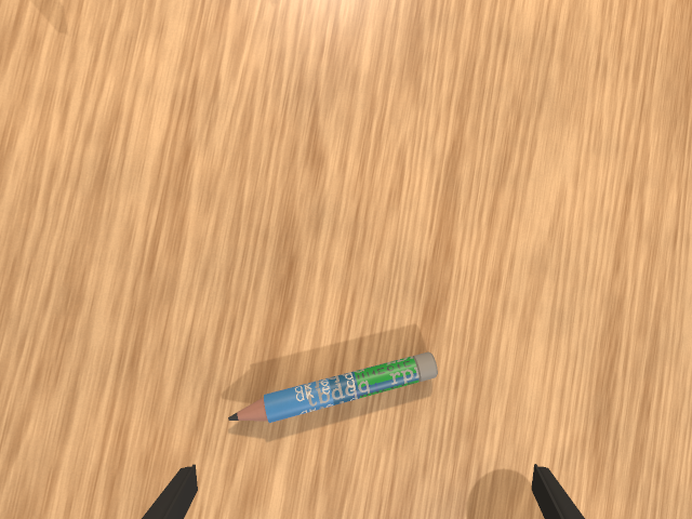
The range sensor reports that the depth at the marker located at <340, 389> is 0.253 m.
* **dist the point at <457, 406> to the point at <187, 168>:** 0.205 m
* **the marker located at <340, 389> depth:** 0.253 m
